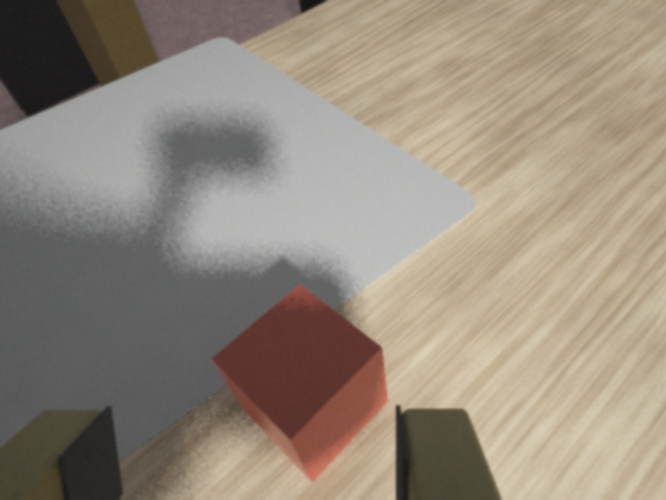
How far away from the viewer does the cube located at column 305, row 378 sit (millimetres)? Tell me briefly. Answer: About 137 mm from the camera.
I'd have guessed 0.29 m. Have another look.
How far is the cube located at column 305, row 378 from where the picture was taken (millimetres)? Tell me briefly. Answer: Roughly 137 mm.
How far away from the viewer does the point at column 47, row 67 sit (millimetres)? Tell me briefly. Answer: Maybe 1959 mm.
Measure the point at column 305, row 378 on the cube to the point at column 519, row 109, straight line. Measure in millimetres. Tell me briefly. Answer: Close to 200 mm.
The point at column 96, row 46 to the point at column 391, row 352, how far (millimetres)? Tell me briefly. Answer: Around 1601 mm.
